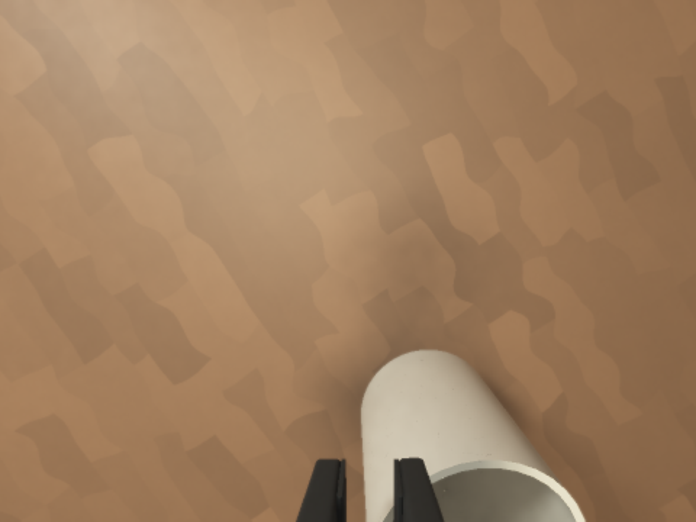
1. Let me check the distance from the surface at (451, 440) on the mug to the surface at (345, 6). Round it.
9 inches.
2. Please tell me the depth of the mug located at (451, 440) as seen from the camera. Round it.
6 inches.
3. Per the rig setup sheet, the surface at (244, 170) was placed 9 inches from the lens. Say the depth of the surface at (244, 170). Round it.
9 inches.
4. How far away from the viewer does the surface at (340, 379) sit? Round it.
10 inches.
